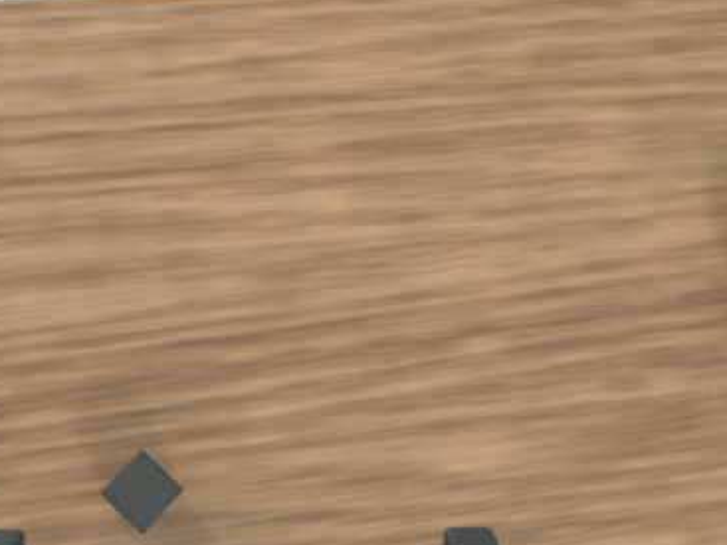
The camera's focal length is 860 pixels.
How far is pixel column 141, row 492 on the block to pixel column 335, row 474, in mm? 93 millimetres
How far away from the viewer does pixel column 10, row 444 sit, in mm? 357 millimetres
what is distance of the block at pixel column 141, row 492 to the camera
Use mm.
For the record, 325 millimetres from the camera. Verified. 325 millimetres
